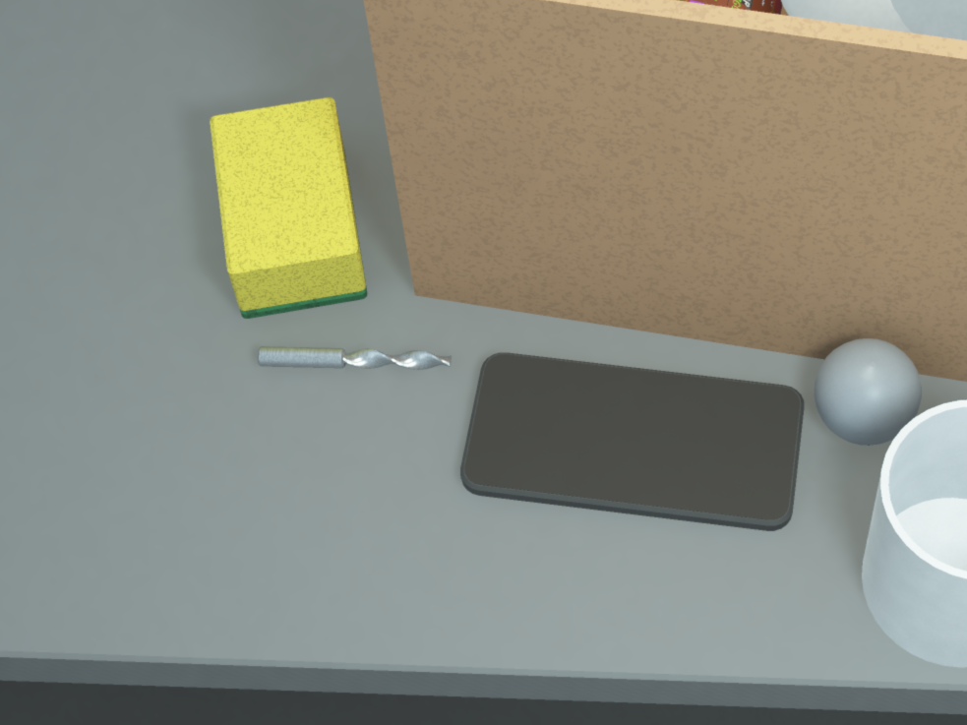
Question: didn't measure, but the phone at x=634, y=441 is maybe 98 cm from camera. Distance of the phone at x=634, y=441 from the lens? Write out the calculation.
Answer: True size ≈ 14.3 cm
Edges: (470, 421), (798, 460)
Apparent size = √((798 − 470)² + (460 − 421)²) = 330 px
Focal length ≈ 2090 px
Distance from the camera = focal length × true size ÷ apparent size = 2090 × 14.3 ÷ 330 = 90.6 cm
